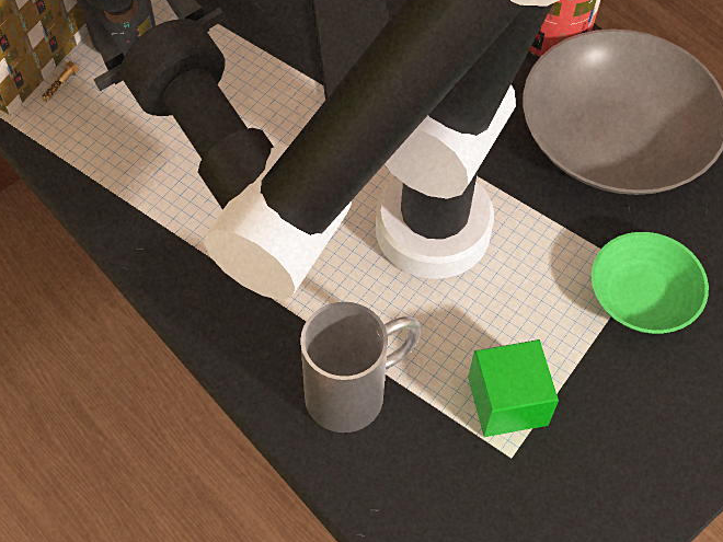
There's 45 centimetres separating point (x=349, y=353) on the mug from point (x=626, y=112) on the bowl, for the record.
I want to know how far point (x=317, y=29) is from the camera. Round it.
The depth is 134 centimetres.

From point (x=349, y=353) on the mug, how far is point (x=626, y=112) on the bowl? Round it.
Straight line: 45 centimetres.

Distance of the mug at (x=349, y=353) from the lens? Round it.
The camera is 111 centimetres from the mug at (x=349, y=353).

